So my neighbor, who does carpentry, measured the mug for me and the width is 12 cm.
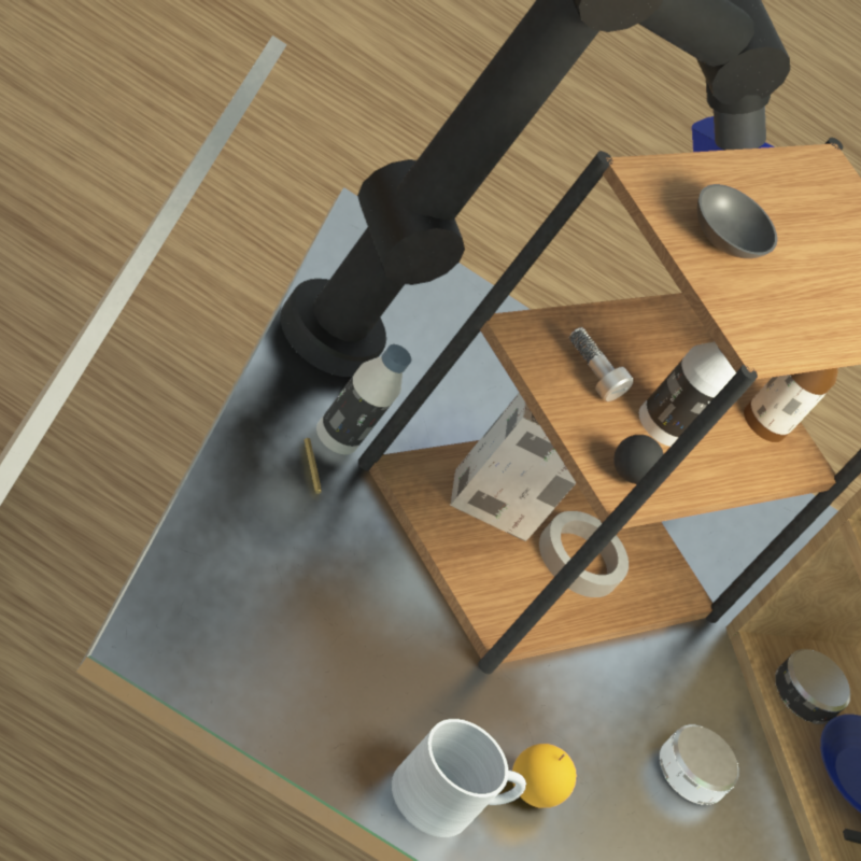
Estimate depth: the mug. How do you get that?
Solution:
Actual size = 12.0 cm (given)
Edge pixels: (405, 815), (497, 745)
Apparent size = sqrt((497 - 405)^2 + (815 - 745)^2) = 116 px
Focal length ≈ 2880 px
Depth = focal length * actual size / apparent size = 2880 * 12.0 / 116 = 297.9 cm
